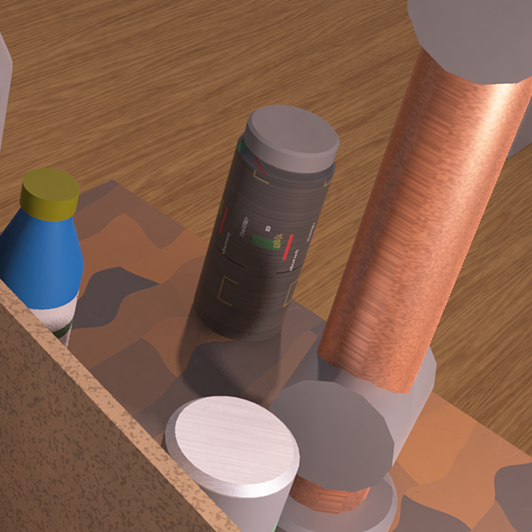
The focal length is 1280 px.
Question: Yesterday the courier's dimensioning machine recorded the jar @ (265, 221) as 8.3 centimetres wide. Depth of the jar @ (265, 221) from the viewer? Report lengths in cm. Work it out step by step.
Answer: Physical size ~ 8.3 cm (given)
Opposite edges: (219, 208), (311, 239)
Size in pixels = sqrt((311 - 219)**2 + (239 - 208)**2) = 97 px
Depth = focal length * physical size / size in pixels = 1280 * 8.3 / 97 = 109.5 cm
